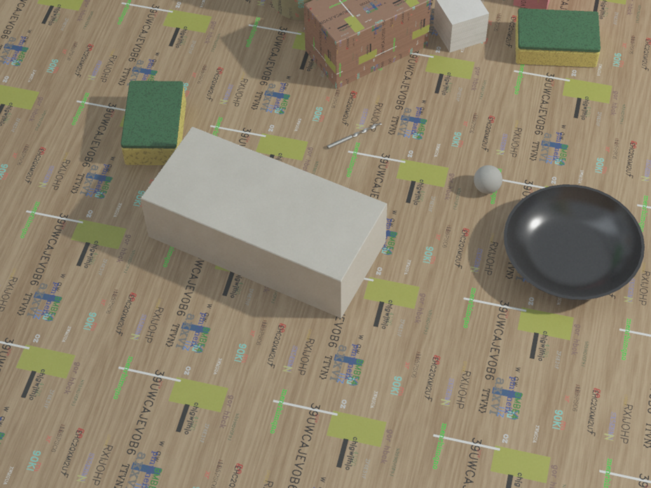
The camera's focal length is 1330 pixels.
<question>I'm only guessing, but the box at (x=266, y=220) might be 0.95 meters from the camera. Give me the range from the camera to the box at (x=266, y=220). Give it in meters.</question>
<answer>Depth: 1.31 meters.</answer>
